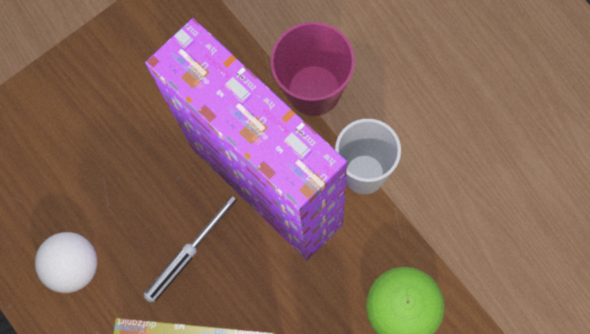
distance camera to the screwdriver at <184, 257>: 101.5 cm.
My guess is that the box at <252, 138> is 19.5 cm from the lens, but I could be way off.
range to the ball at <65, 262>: 96.9 cm.
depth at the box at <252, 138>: 77.3 cm.
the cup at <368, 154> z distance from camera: 104.3 cm.
